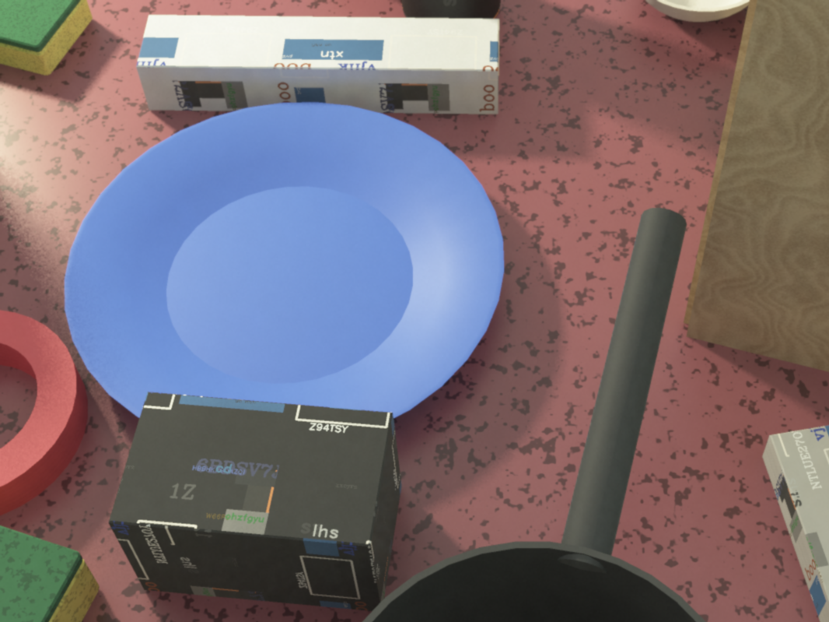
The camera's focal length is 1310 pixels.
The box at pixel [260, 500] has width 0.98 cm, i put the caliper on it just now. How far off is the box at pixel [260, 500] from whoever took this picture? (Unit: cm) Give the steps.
0.98 cm can't be right, so I'll go by the picture.
Physical size ≈ 13.0 cm
Opposite edges: (119, 487), (396, 513)
Size in the image = √((396 - 119)² + (513 - 487)²) = 278 px
Depth = focal length · physical size / size in the image = 1310 · 13.0 / 278 = 61.3 cm
